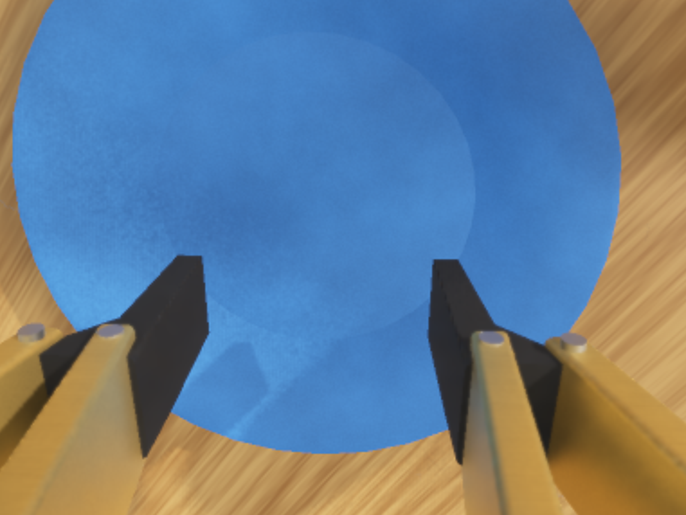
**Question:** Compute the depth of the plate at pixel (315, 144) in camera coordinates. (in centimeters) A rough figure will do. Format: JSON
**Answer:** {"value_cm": 18}

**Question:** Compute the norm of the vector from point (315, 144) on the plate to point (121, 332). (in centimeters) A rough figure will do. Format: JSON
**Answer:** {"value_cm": 10}

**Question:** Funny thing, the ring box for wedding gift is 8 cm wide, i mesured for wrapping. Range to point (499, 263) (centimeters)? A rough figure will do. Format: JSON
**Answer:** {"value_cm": 19}

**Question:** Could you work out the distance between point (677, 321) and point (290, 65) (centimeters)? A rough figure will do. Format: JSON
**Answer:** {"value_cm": 17}

